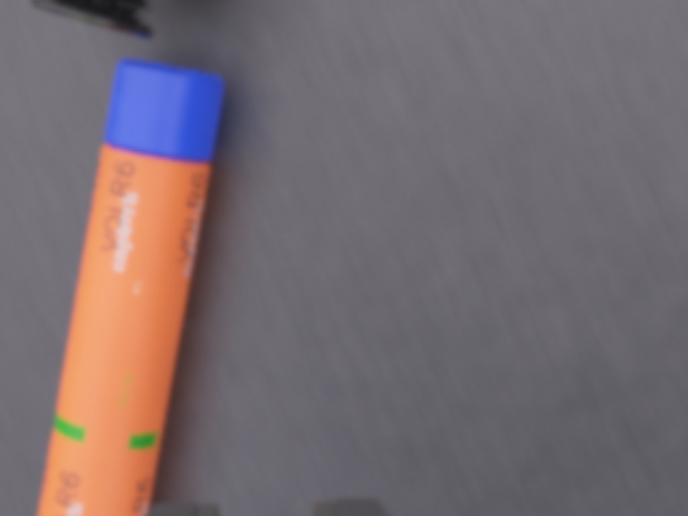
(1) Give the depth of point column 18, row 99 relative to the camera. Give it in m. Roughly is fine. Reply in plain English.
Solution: Close to 0.24 m.
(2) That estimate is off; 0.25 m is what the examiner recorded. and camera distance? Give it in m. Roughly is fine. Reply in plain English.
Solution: That's 0.25 m.
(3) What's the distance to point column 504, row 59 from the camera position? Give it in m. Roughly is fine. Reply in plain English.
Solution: The camera is 0.24 m from point column 504, row 59.
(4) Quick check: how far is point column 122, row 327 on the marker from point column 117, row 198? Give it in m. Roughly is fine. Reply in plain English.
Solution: 0.02 m
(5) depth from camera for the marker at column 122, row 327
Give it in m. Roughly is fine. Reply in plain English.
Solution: The depth is 0.23 m.
